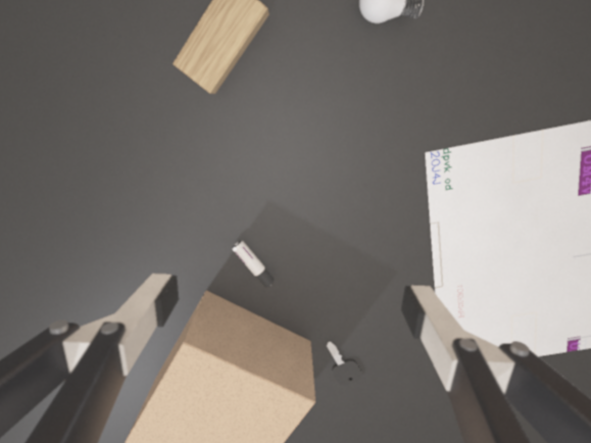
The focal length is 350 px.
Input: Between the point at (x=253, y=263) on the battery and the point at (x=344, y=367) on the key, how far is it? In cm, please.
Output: 13.7 centimetres
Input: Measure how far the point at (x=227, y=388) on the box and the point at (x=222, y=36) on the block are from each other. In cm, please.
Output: 23.9 centimetres
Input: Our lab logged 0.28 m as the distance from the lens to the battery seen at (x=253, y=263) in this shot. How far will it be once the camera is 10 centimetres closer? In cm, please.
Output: 18 centimetres
